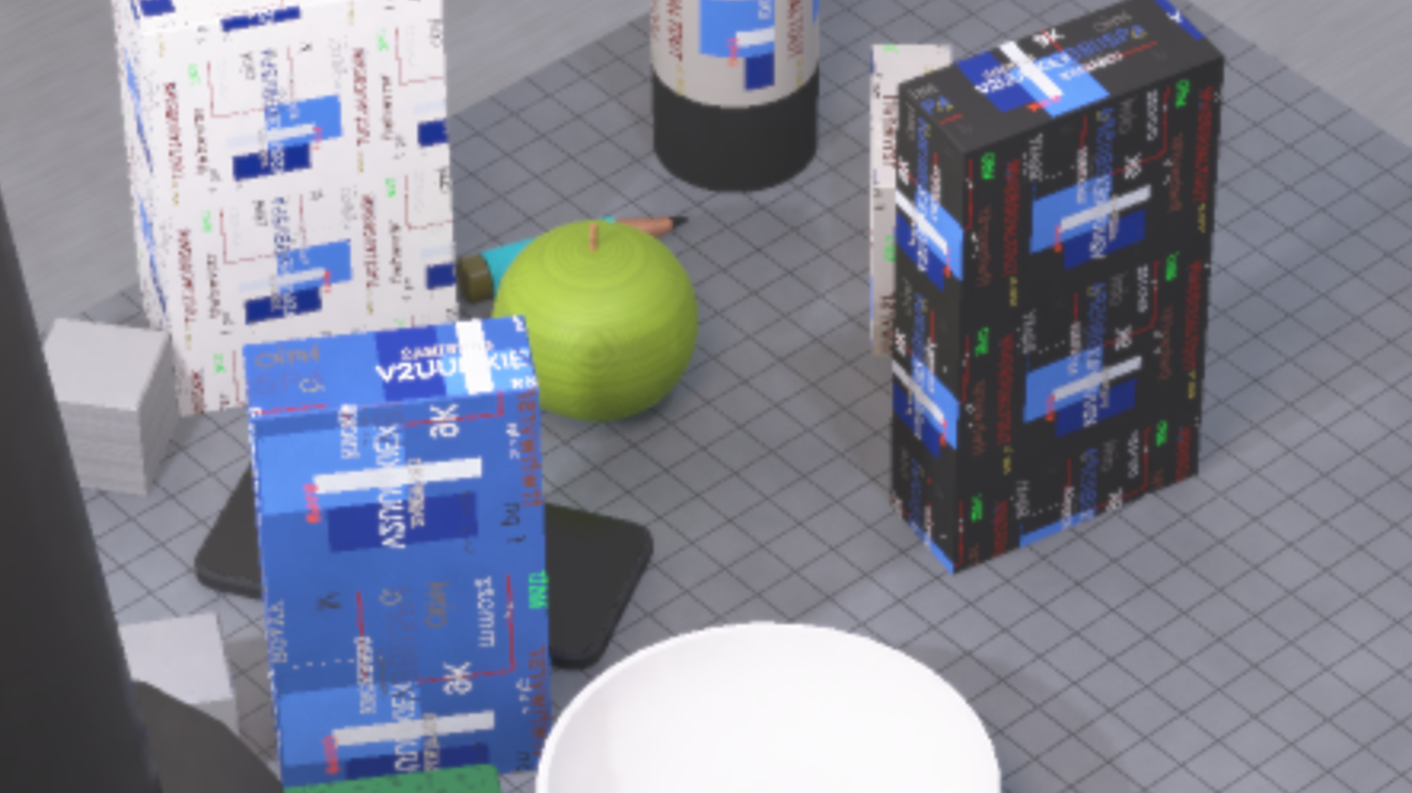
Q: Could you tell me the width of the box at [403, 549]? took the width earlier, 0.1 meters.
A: 0.1 meters
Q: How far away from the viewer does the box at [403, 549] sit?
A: 2.02 meters
